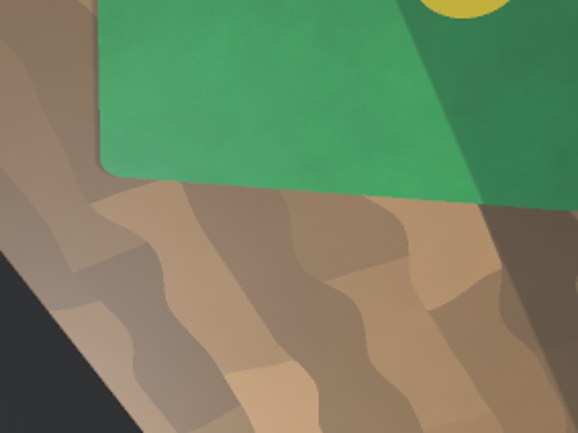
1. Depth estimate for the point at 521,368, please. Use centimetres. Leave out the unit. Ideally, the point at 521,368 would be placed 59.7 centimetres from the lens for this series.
50.5
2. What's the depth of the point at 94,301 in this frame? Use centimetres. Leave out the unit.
47.8
